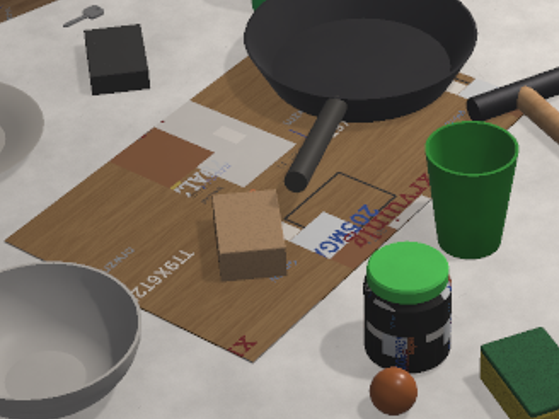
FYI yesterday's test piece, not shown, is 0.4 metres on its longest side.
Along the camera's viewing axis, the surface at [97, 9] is 2.1 metres out.
